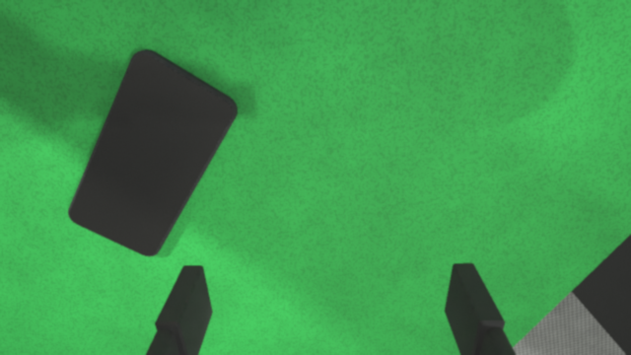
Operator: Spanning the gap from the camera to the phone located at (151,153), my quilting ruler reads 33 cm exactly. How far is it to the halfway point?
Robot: 16.5 cm
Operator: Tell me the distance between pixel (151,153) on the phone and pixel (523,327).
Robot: 44.4 cm
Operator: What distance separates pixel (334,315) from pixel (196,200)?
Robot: 20.2 cm
